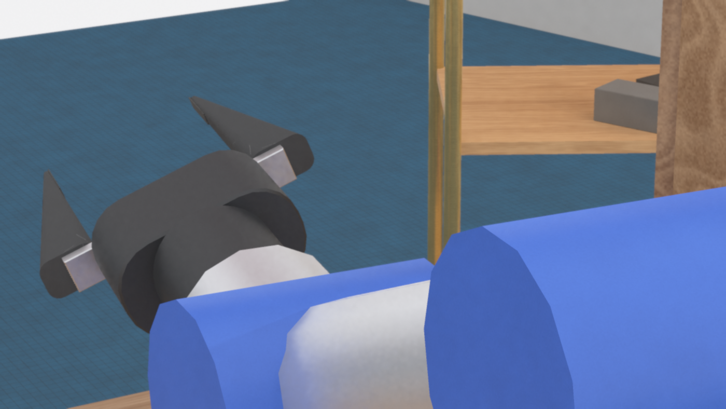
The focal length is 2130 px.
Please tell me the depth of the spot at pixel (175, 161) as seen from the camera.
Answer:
4.385 metres
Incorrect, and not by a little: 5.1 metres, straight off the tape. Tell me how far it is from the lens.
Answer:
5.1 metres
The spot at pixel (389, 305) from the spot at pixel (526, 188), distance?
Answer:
4.087 metres
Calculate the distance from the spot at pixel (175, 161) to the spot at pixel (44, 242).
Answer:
3.952 metres
